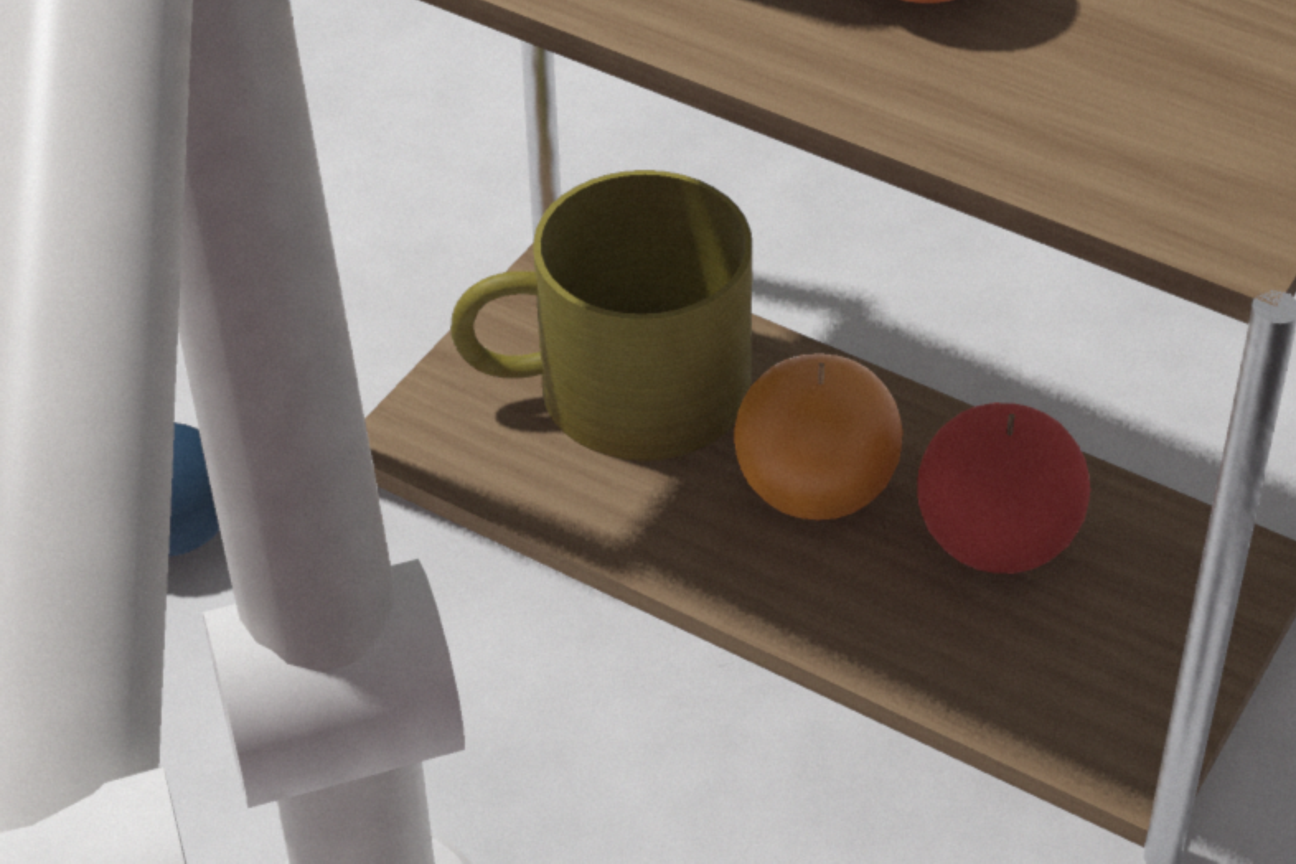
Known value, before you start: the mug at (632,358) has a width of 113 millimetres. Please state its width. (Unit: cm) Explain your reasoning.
Actual span ≈ 11.3 cm (your figure)
There's nothing to calculate: the width is 11.3 cm.
